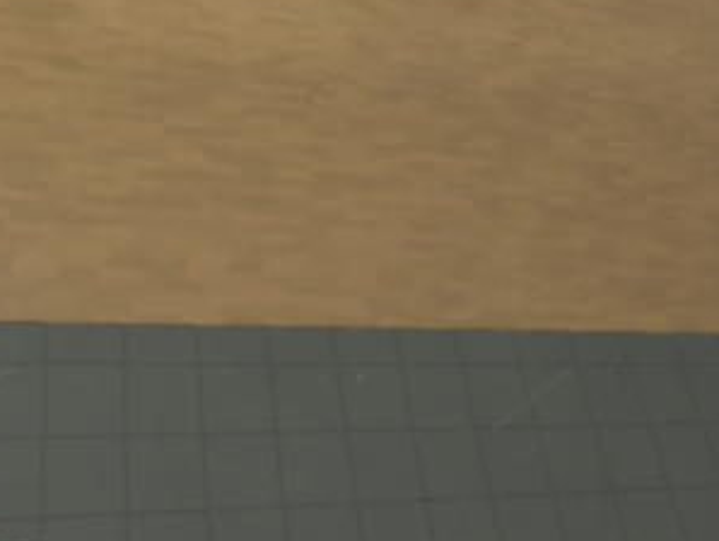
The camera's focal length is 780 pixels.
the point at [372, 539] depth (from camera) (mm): 284
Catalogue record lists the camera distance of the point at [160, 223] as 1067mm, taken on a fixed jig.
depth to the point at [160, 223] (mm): 1067
